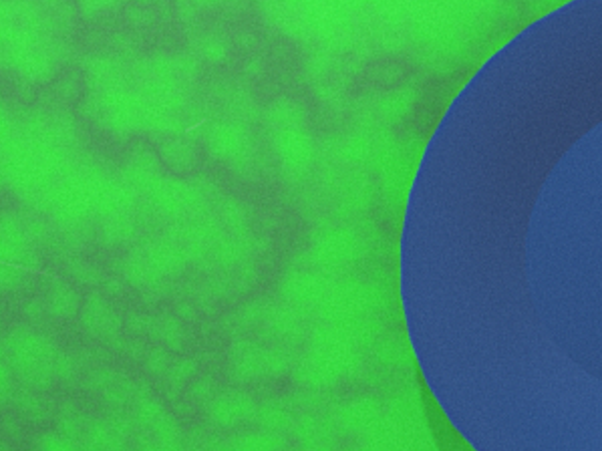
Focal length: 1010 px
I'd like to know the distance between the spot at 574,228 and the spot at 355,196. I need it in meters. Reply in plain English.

Close to 0.068 m.

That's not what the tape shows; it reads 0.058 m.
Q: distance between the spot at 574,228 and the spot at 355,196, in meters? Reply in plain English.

According to the information above, 0.058 m.

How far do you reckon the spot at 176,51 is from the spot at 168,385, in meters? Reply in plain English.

0.092 m

